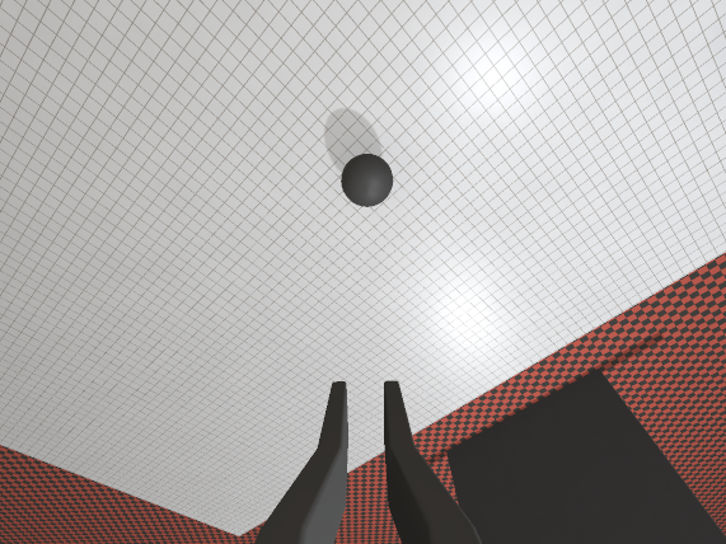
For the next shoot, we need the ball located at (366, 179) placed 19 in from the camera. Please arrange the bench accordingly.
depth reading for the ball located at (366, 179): 14 in
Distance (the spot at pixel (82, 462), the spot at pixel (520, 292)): 33 in
